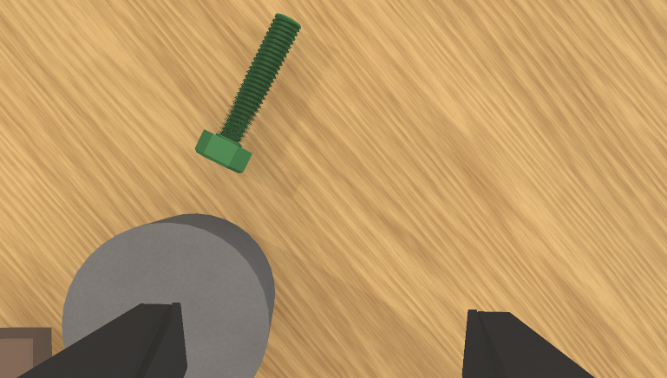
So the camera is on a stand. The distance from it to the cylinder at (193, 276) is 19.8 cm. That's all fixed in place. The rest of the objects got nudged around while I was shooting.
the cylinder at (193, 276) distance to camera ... 19.8 cm.
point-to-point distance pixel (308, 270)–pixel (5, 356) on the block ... 11.3 cm.
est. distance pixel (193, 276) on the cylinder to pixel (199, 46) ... 9.8 cm.
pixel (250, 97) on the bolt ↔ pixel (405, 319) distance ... 10.5 cm.
